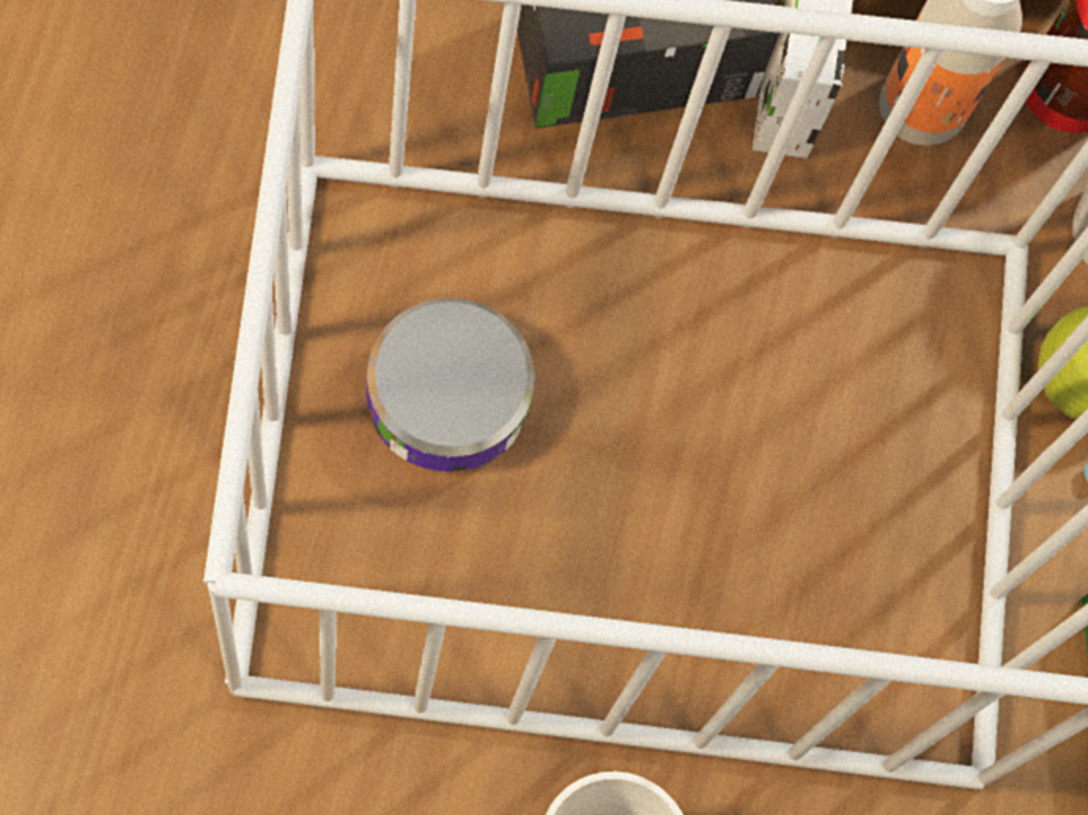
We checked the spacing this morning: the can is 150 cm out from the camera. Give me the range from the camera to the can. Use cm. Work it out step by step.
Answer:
Distance = 150.0 cm (your figure)
No estimate is needed, so the answer is 150.0 cm.
